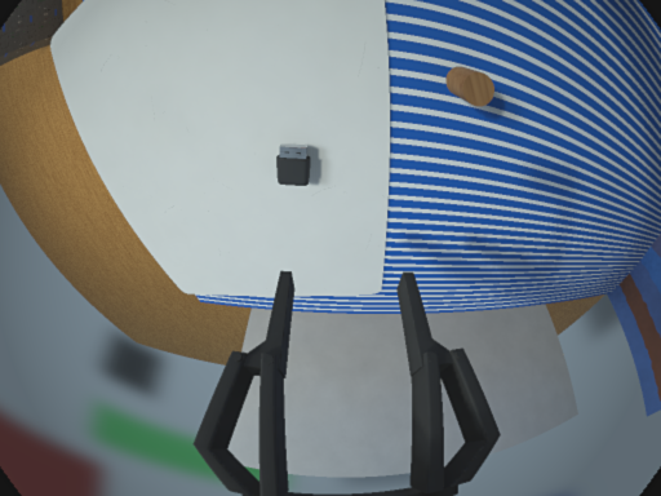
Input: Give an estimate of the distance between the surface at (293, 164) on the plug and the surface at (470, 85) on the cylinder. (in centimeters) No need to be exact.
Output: ~13 cm.
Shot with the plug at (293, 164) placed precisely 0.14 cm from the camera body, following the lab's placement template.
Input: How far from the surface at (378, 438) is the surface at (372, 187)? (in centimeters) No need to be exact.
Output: ~53 cm.
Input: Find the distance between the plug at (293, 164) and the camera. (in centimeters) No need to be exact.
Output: Roughly 18 cm. The 0.14 cm figure must have the wrong number or unit.
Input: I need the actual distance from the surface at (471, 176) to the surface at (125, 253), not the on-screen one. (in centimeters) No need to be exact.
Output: ~261 cm.
